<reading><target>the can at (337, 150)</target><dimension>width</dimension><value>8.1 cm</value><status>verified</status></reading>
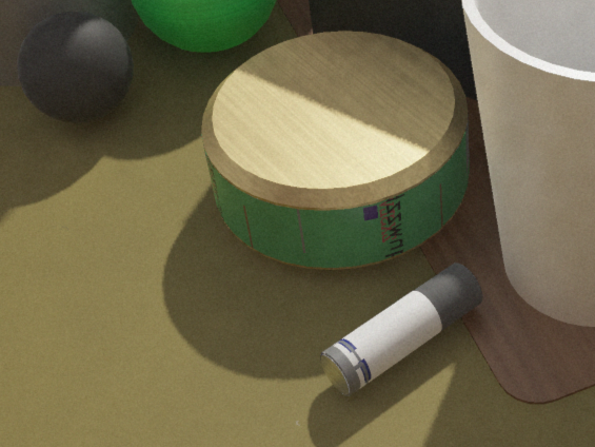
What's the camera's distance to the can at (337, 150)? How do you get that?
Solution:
Physical size ≈ 8.1 cm (your figure)
Edges: (209, 170), (467, 130)
Size in pixels = √((467 - 209)² + (170 - 130)²) = 261 px
Focal length ≈ 1160 px
Depth = focal length × physical size / size in pixels = 1160 × 8.1 / 261 = 36.0 cm
